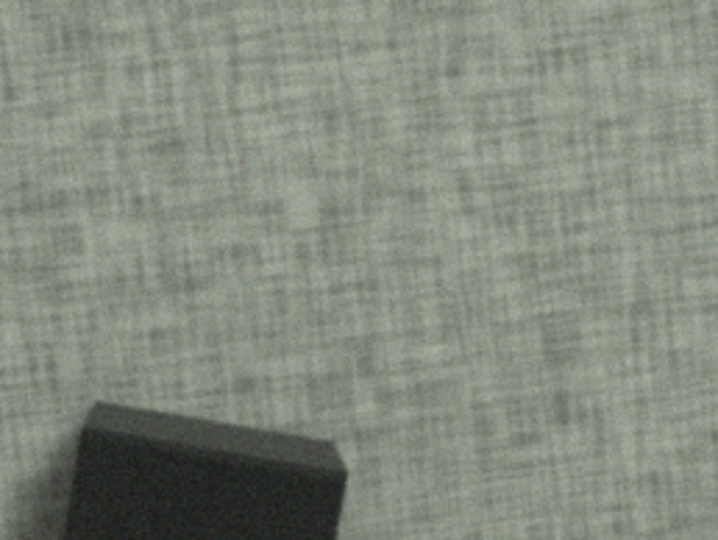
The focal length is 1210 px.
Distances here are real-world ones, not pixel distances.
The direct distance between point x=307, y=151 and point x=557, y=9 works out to 5.5 centimetres.
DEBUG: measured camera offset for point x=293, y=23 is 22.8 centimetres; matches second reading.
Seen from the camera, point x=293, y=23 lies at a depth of 22.8 centimetres.
